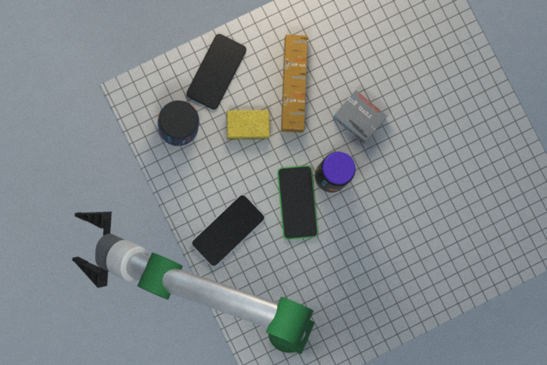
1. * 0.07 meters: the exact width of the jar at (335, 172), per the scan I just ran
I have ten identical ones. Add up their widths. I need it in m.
0.7 meters.
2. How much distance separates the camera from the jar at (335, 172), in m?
3.05 meters.
